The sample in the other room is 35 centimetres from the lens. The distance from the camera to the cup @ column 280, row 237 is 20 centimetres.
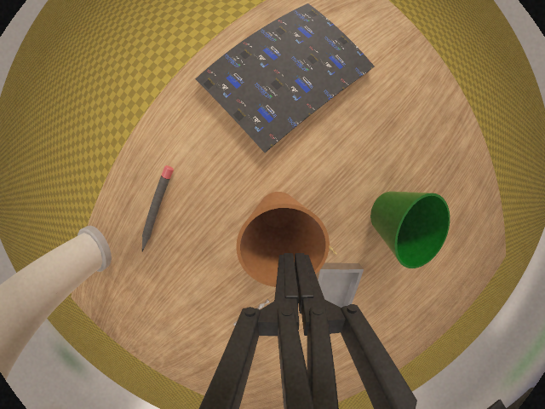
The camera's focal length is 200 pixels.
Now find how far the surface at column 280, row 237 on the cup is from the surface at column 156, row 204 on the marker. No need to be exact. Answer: Around 15 centimetres
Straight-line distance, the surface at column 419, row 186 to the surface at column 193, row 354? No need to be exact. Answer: Around 47 centimetres
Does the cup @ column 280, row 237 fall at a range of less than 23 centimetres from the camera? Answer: Yes
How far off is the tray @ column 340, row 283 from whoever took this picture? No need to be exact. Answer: Around 24 centimetres
